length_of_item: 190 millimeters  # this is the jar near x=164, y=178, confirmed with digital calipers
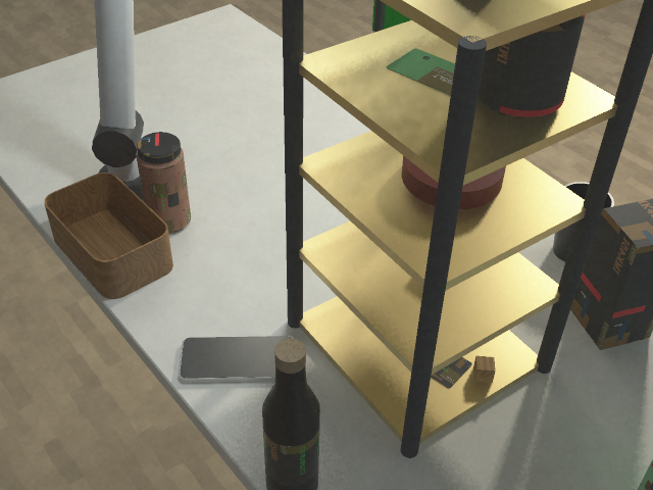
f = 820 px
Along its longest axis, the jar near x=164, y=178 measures 190 millimeters.
